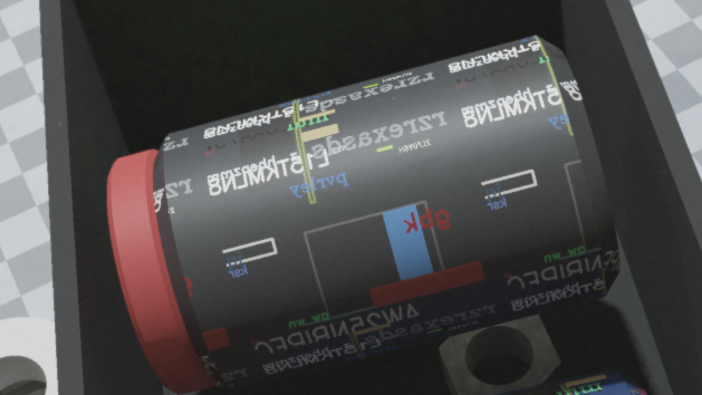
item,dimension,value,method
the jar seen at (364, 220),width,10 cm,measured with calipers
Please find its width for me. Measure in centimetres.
Based on your figure, 10 cm.
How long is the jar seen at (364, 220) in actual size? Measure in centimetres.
17.5 cm end to end.
